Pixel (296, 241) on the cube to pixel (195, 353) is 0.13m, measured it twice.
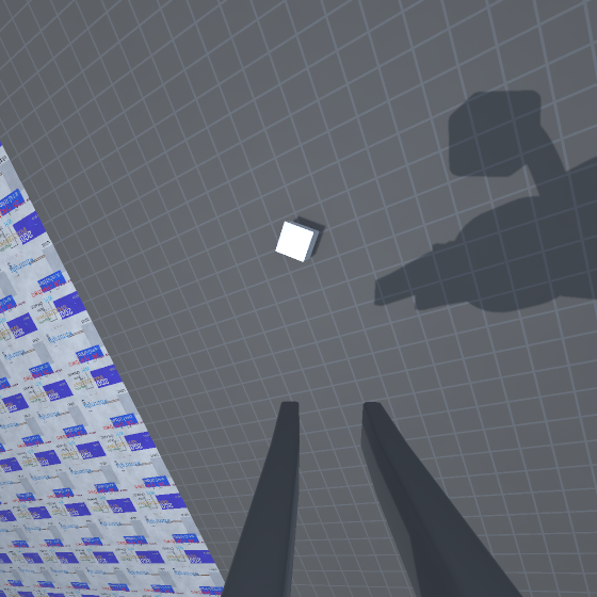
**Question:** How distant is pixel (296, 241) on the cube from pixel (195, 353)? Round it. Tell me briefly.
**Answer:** Pixel (296, 241) on the cube and pixel (195, 353) are 0.13m apart.

